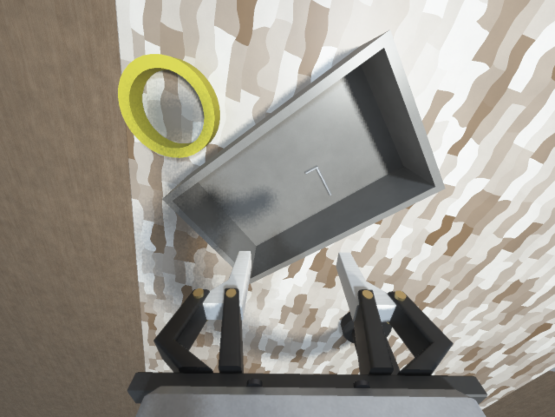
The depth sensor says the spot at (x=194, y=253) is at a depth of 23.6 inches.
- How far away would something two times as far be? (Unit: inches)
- 47.2 inches
